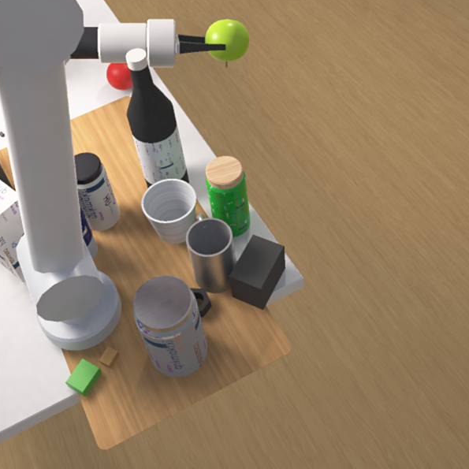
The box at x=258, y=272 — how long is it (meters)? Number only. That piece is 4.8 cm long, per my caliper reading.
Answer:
0.048
